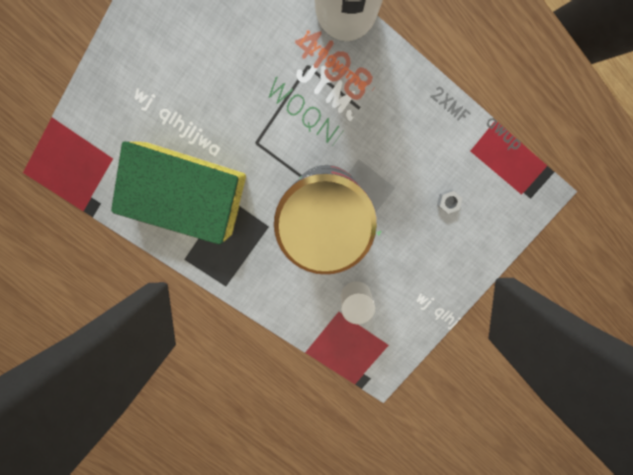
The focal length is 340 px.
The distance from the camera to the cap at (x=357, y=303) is 325 millimeters.
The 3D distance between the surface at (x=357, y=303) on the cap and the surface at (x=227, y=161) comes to 182 millimeters.
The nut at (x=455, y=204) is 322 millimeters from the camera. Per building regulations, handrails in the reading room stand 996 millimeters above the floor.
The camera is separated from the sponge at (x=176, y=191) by 300 millimeters.
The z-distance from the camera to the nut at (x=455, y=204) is 322 millimeters.
